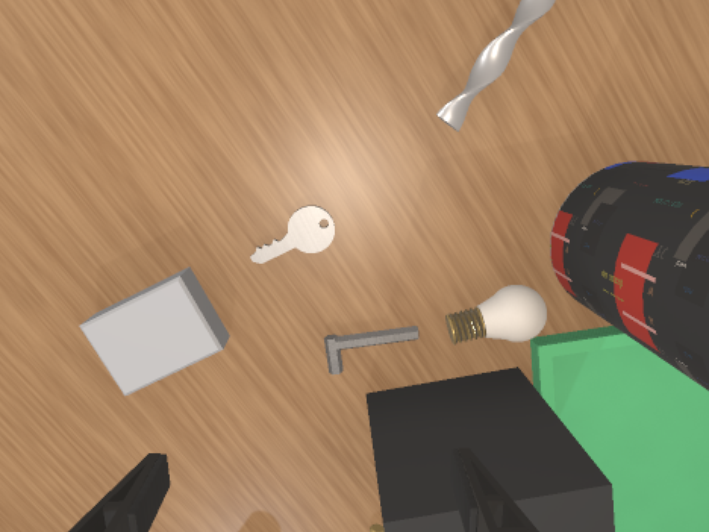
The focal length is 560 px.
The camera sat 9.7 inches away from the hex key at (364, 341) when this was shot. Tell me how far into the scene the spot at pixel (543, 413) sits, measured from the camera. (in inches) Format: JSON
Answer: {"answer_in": 8.5}
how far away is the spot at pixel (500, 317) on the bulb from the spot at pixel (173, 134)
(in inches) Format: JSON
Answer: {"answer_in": 6.1}
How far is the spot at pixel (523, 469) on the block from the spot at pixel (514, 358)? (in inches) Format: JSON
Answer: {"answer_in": 3.1}
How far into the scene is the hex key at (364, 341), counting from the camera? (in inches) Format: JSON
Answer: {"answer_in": 9.7}
